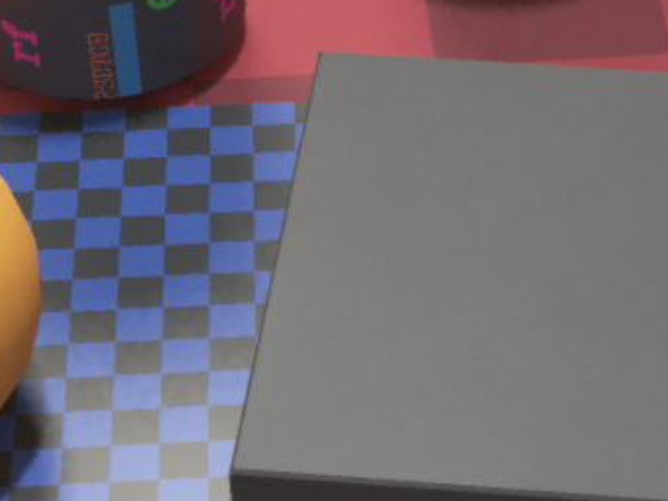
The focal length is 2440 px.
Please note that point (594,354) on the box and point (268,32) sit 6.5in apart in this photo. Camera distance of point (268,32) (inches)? 23.1
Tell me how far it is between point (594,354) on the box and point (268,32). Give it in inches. 6.5
